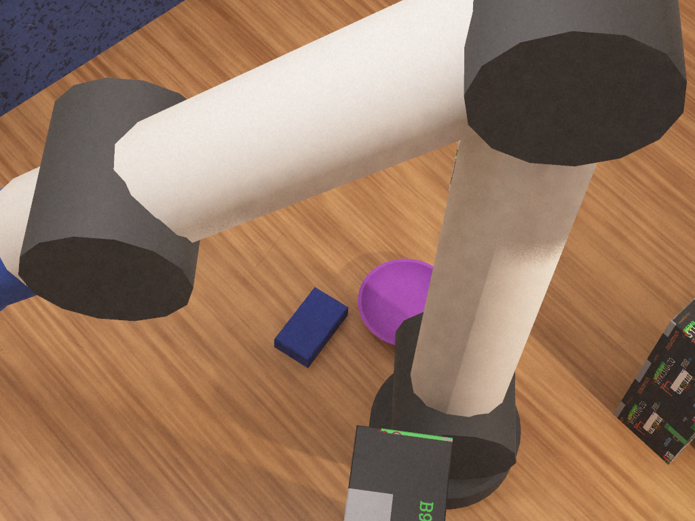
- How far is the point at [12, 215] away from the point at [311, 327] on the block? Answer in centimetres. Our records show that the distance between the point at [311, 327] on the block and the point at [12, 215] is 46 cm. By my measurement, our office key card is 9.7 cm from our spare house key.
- 46 cm
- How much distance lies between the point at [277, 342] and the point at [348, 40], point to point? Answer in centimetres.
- Approximately 57.6 cm
